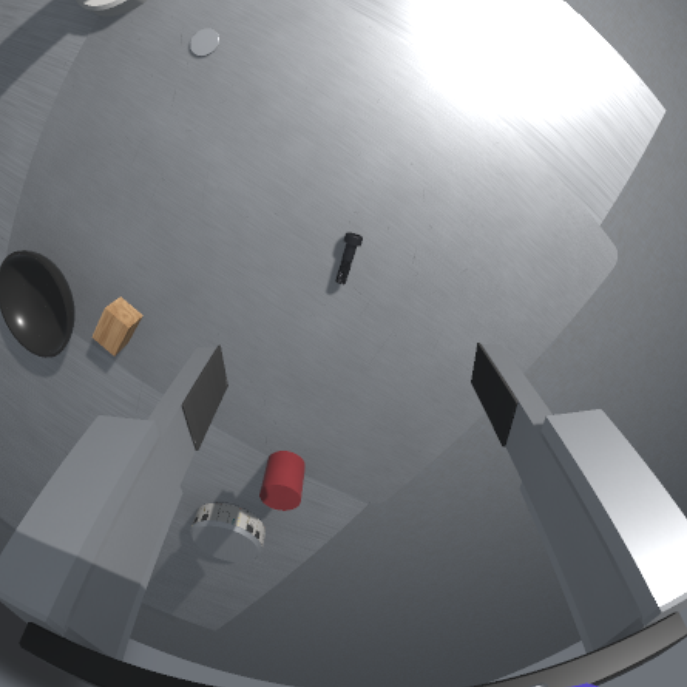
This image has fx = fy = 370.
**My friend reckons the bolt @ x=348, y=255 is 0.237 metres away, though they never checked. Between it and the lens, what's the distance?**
0.245 metres

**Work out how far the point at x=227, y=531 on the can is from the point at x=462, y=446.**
0.954 metres

